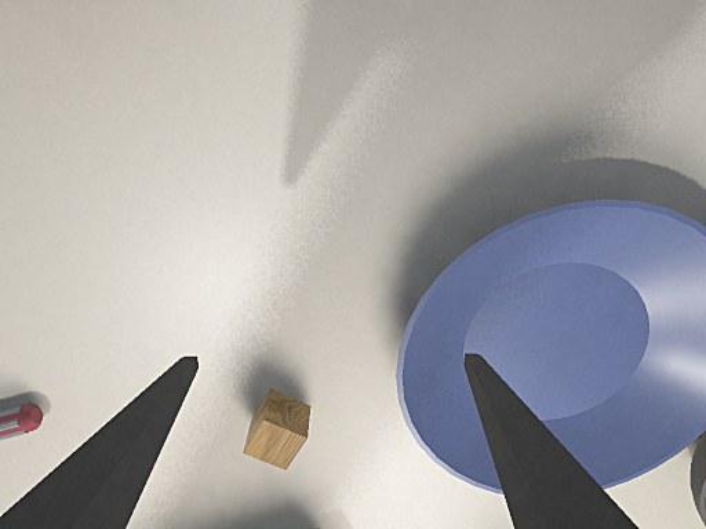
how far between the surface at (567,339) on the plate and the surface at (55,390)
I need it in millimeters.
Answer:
273 millimeters
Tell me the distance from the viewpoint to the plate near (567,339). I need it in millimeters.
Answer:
249 millimeters
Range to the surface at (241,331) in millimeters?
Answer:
249 millimeters
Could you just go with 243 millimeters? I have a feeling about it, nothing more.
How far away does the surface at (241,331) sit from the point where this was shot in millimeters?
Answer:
249 millimeters
